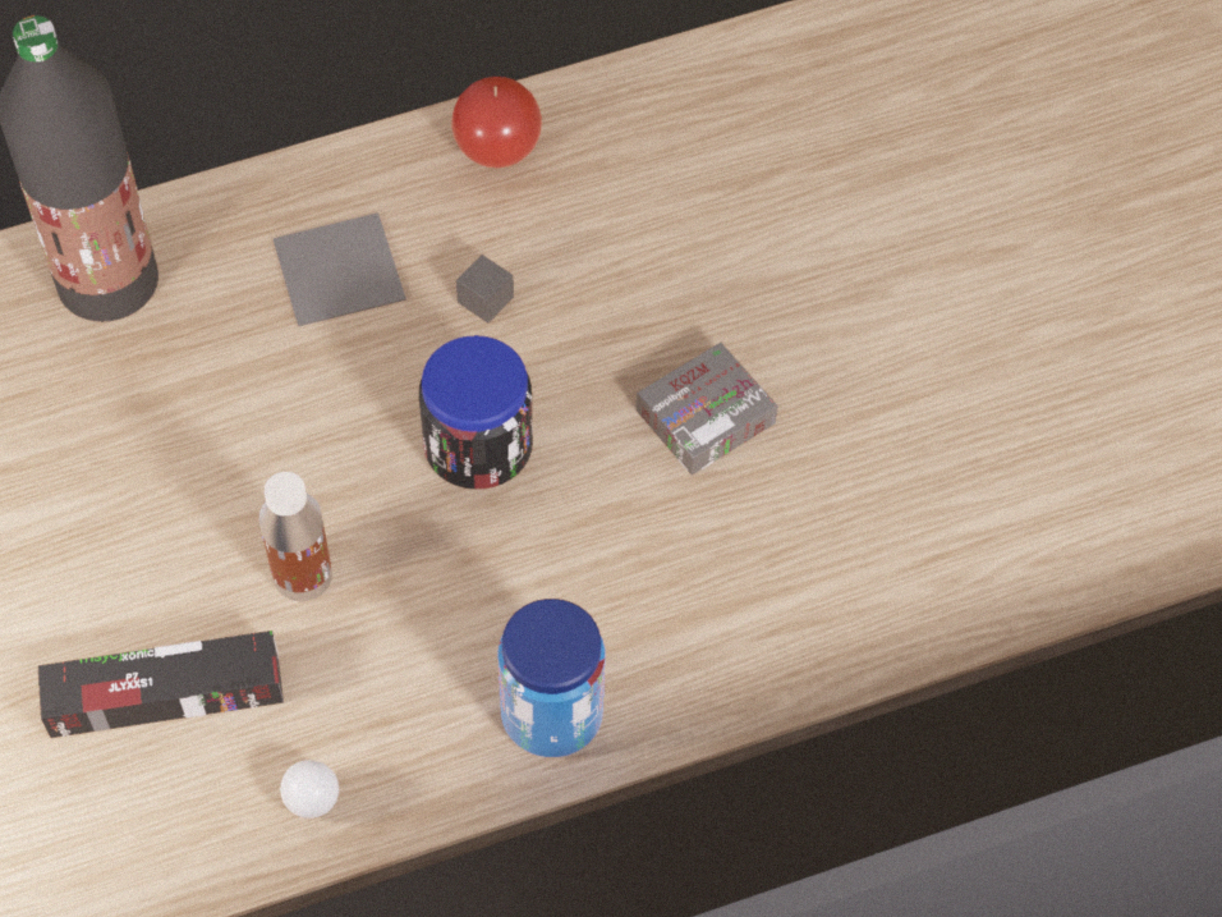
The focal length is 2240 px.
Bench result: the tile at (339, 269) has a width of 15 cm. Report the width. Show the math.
Actual span ~ 15.0 cm (given)
No estimate is needed, so the answer is 15.0 cm.
